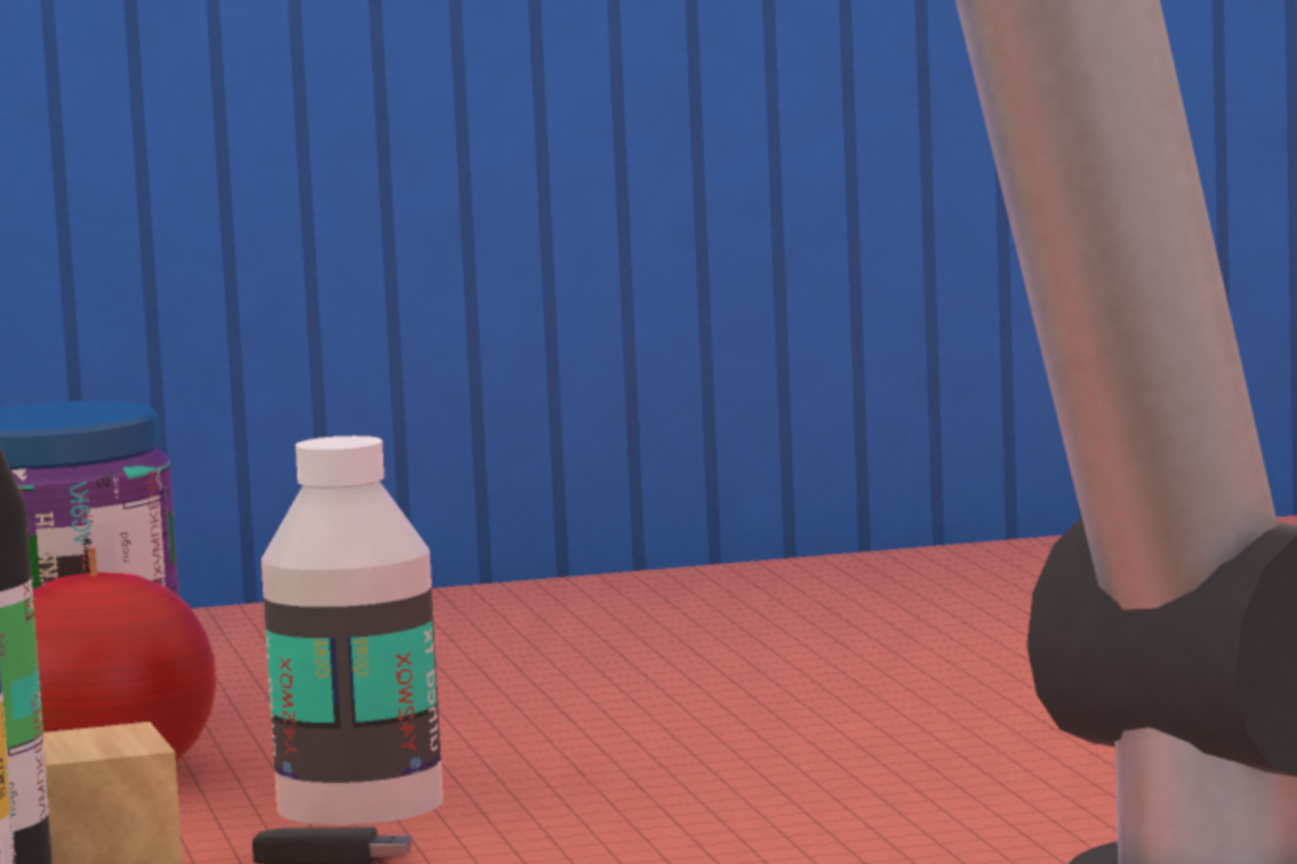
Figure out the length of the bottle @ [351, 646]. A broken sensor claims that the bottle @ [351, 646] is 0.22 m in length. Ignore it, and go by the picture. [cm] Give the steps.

Depth ≈ 143.9 cm
Edges: (337, 438), (361, 822)
Span in the image = √((361 − 337)² + (822 − 438)²) = 385 px
Focal length ≈ 4150 px
Real span = depth × span in the image / focal length = 143.9 × 385 / 4150 = 13.3 cm
